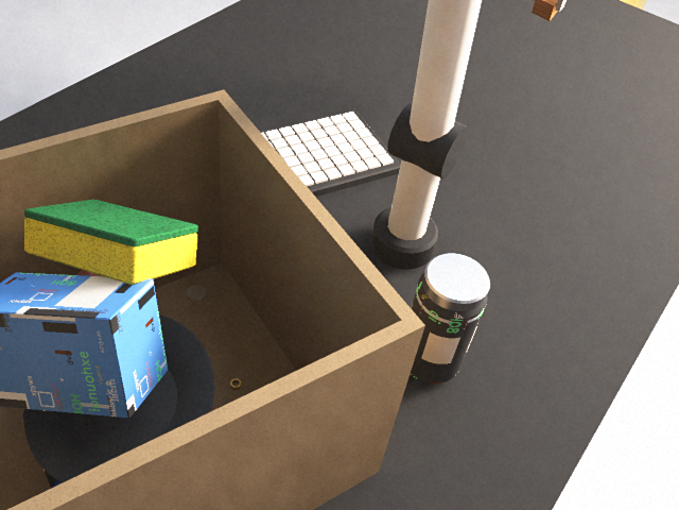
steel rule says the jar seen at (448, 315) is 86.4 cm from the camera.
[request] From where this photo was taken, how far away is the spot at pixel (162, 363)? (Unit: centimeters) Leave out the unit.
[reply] 73.1
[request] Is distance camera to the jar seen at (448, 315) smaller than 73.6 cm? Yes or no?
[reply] no
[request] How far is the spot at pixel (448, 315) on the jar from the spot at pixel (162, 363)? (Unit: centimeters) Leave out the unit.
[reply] 33.9
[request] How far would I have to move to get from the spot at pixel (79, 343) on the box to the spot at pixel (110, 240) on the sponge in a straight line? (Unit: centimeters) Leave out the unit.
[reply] 10.4
